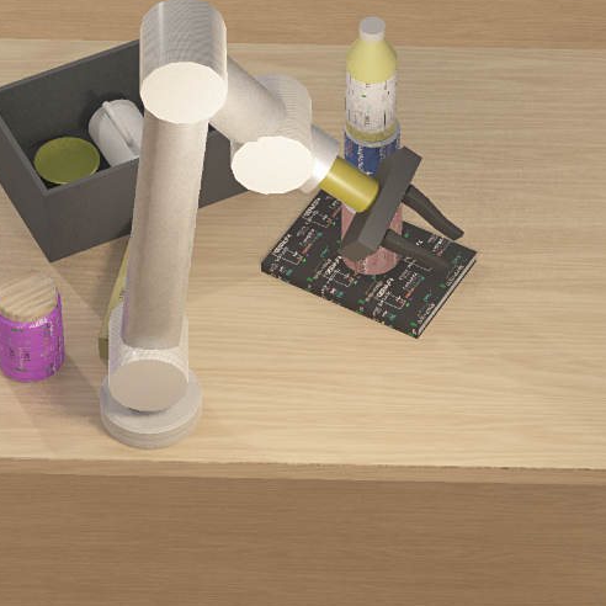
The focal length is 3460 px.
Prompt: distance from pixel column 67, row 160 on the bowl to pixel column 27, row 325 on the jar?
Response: The vector from pixel column 67, row 160 on the bowl to pixel column 27, row 325 on the jar has a length of 0.38 metres.

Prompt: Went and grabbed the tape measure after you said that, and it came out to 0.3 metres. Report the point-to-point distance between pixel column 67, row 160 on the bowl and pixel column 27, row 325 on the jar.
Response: The direct distance between pixel column 67, row 160 on the bowl and pixel column 27, row 325 on the jar works out to 0.3 metres.

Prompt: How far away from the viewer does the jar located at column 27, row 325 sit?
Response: The z-distance from the camera to the jar located at column 27, row 325 is 3.21 metres.

